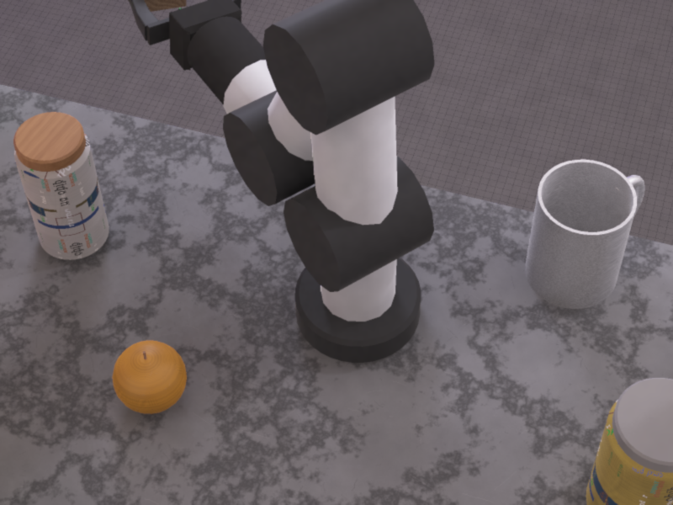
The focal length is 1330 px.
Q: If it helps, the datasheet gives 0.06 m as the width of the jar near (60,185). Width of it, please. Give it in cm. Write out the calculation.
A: Real size = 6.0 cm (from the question)
No estimate is needed, so the answer is 6.0 cm.
